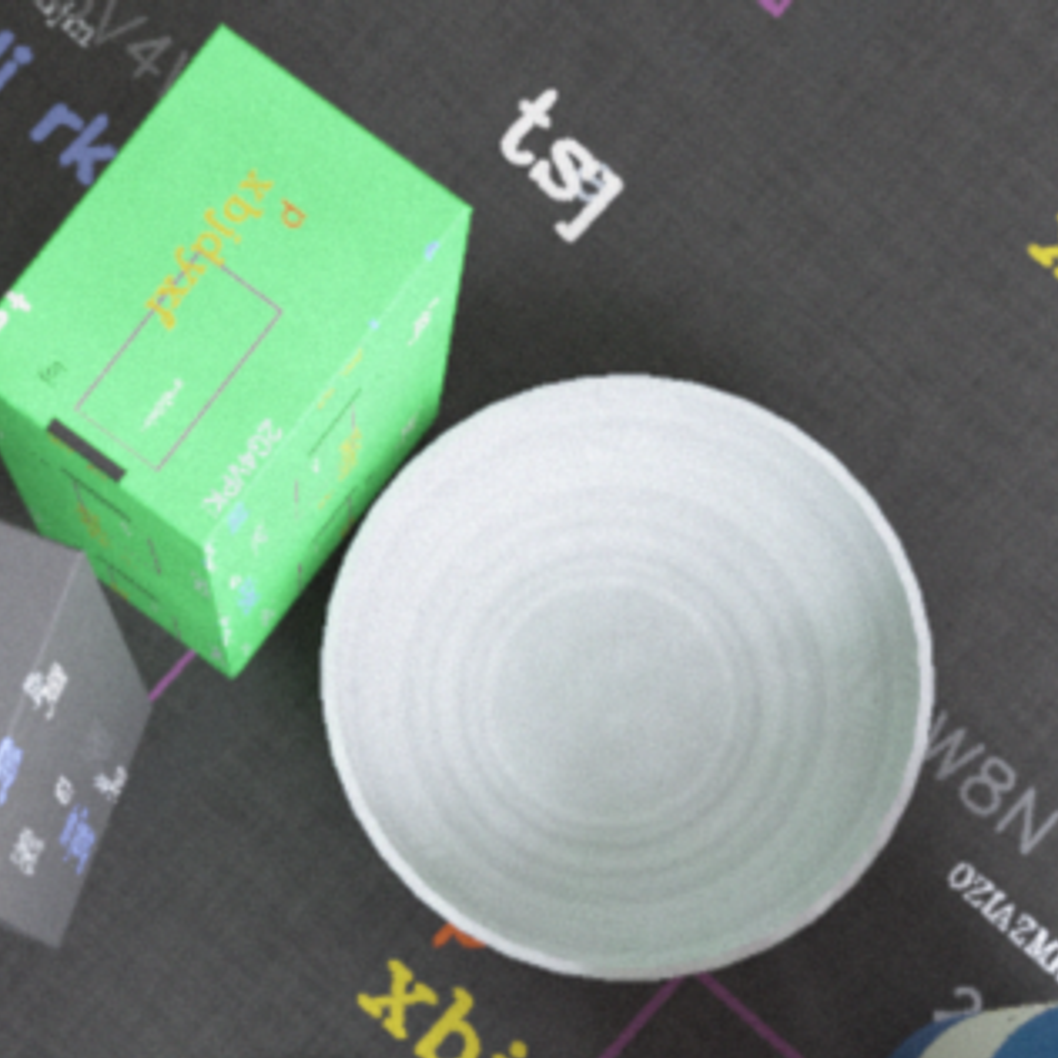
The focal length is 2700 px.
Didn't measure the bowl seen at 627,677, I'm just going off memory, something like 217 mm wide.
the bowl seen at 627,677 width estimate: 155 mm.
